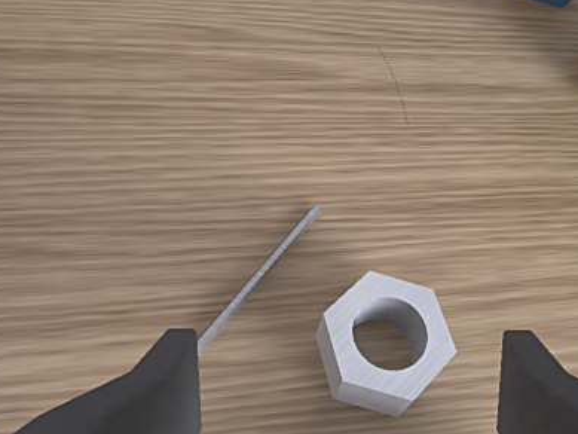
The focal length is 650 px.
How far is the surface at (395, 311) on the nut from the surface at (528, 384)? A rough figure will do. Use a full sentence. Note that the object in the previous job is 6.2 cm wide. The straight-line distance between the surface at (395, 311) on the nut and the surface at (528, 384) is 7 cm.
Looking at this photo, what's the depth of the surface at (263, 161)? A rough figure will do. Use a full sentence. The z-distance from the camera to the surface at (263, 161) is 22 cm.
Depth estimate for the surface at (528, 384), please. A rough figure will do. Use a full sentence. The depth of the surface at (528, 384) is 11 cm.
